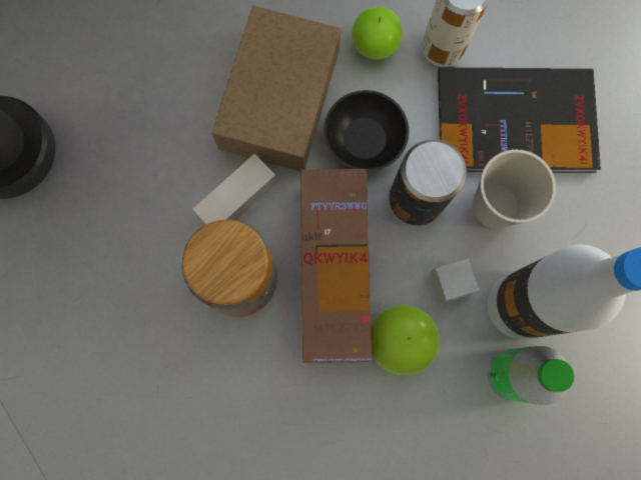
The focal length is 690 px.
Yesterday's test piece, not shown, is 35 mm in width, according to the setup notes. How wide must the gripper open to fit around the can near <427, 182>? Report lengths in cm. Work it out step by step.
Depth ≈ 69.3 cm
Edges: (402, 163), (449, 201)
Size in the image = √((449 − 402)² + (201 − 163)²) = 60 px
Actual size = depth × size in the image ÷ focal length = 69.3 × 60 ÷ 690 = 6.0 cm
